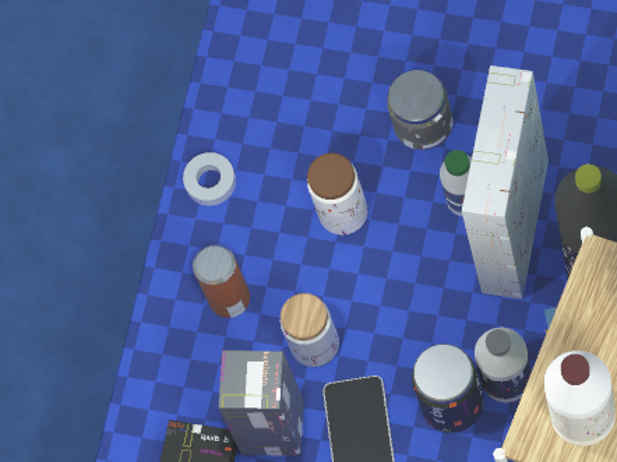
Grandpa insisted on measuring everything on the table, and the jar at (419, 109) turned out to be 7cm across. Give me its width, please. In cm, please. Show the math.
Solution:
Actual size: about 7.0 cm (given)
There's nothing to calculate: the width is 7.0 cm.
